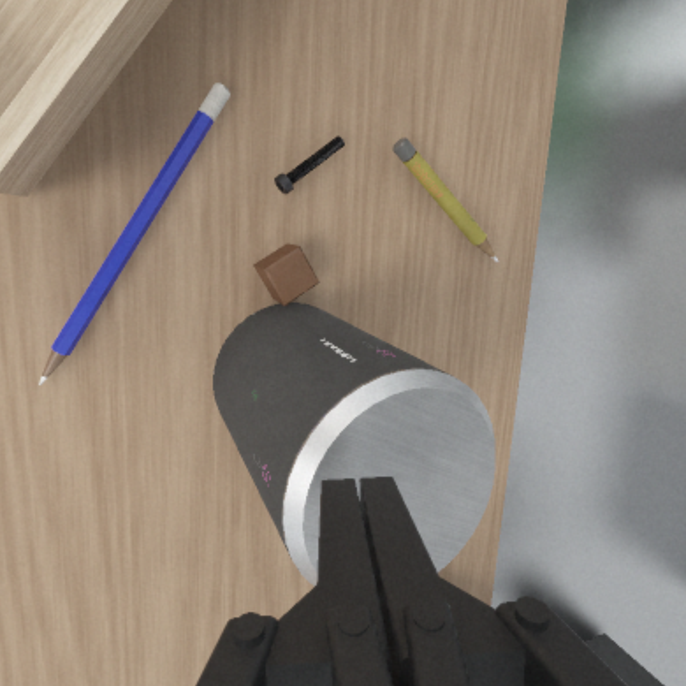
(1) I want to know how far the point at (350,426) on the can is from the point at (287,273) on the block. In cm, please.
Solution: 9.6
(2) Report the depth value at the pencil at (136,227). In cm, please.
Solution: 17.7
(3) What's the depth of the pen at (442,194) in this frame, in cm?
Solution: 23.8
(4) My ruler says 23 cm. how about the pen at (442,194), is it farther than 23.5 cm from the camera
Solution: No.
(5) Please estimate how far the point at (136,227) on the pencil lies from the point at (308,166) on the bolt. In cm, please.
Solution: 7.9
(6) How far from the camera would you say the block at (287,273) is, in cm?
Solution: 19.3
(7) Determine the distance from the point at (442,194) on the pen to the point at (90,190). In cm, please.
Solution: 16.3
